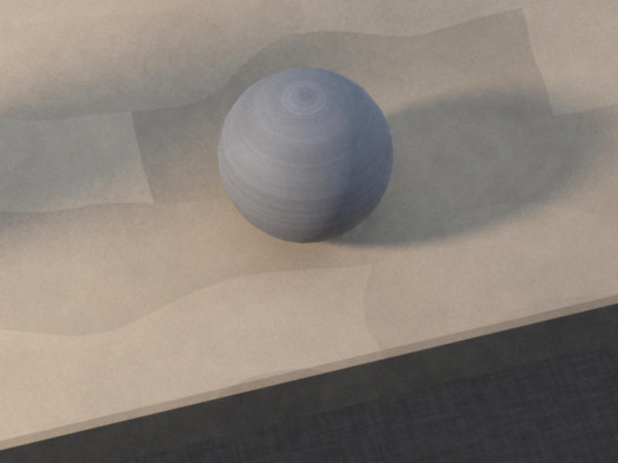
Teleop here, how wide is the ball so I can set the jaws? Around 5.5 centimetres.
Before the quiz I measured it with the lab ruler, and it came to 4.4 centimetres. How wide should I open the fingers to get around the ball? 4.4 centimetres.
